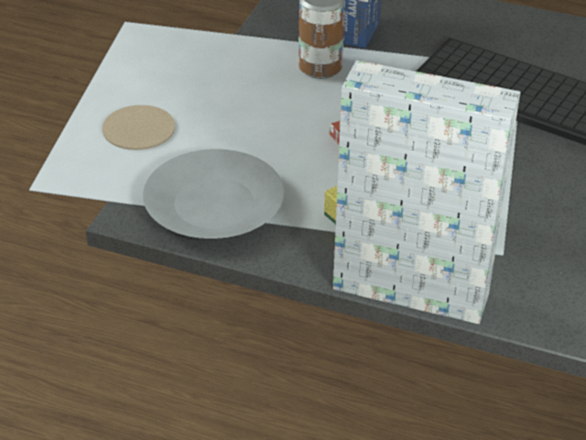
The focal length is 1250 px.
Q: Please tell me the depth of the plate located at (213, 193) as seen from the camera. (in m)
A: roughly 1.64 m
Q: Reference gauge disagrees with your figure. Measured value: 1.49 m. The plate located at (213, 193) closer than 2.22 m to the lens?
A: yes
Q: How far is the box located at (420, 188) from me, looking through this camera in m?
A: roughly 1.24 m
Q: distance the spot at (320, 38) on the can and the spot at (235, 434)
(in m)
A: roughly 0.87 m
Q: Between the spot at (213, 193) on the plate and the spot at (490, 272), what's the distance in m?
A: roughly 0.36 m
